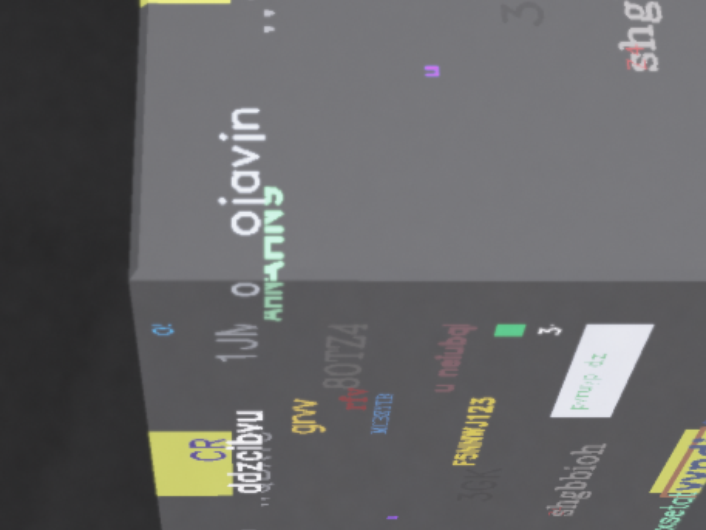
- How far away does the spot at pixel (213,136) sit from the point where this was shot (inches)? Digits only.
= 5.9
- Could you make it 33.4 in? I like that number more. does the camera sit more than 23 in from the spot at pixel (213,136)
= no
